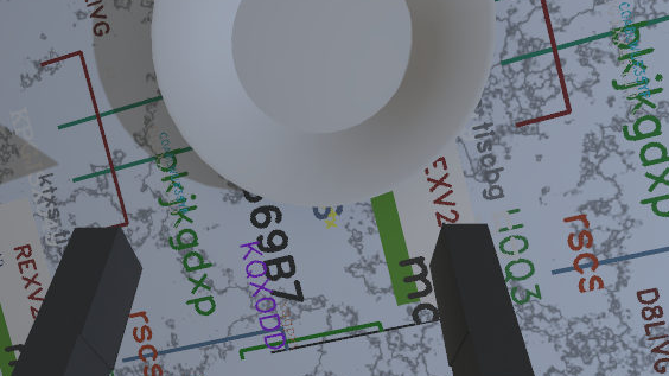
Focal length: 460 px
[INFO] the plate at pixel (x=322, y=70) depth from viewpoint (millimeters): 222
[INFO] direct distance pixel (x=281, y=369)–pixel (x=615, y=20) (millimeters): 230
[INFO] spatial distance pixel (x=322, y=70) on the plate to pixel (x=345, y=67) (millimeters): 11
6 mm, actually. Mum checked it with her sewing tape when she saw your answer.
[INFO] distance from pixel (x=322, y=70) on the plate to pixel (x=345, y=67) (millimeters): 6
